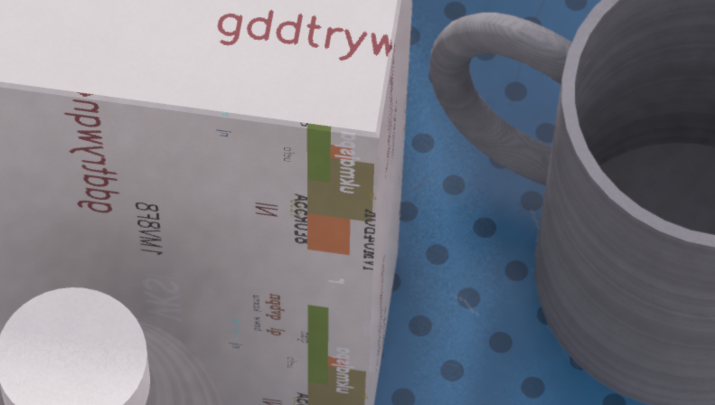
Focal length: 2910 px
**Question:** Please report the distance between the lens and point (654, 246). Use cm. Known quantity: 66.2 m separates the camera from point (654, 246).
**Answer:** Roughly 66.2 cm. The 66.2 m figure must have the wrong number or unit.

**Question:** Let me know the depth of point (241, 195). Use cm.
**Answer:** Point (241, 195) sits about 60.9 cm away.

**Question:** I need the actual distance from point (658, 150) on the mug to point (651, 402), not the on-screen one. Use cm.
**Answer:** Straight line: 7.1 cm.

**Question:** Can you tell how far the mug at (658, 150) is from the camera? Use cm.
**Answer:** Estimated at 76.4 cm.

